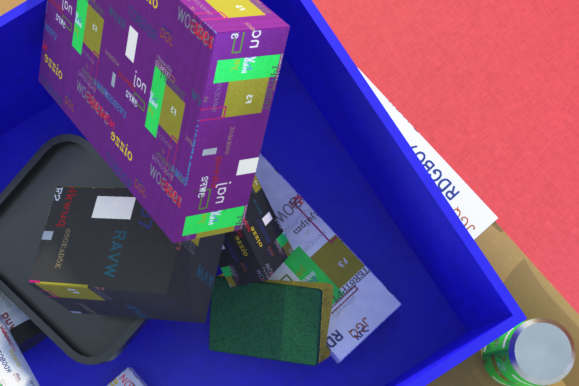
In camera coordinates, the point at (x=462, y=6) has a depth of 1917 mm.
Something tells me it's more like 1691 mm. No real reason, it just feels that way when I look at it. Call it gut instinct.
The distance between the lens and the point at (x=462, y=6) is 1917 mm.
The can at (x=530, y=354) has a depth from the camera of 895 mm.
